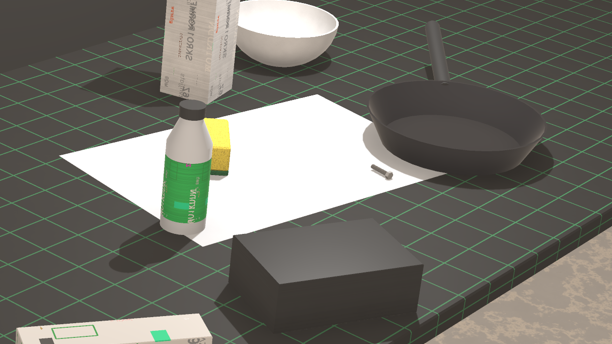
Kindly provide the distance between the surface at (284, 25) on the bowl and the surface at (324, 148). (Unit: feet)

1.3

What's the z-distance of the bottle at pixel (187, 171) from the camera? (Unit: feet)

6.1

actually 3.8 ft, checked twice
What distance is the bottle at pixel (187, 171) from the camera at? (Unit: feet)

3.8

